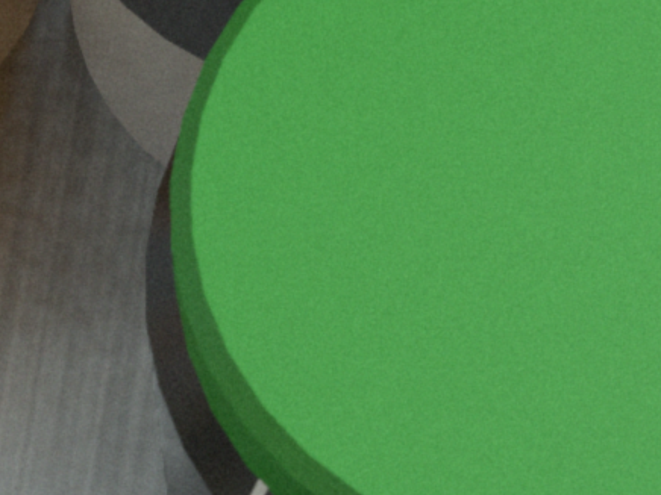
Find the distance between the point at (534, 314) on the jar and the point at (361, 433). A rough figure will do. approximately 0.02m
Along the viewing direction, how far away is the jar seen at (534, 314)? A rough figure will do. approximately 0.28m
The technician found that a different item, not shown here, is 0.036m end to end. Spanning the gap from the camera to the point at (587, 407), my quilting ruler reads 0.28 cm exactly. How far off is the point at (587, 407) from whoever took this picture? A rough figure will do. Roughly 0.28m. The 0.28 cm figure must have the wrong number or unit.
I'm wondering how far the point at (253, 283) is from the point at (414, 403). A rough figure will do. approximately 0.02m
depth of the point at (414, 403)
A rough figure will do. approximately 0.28m
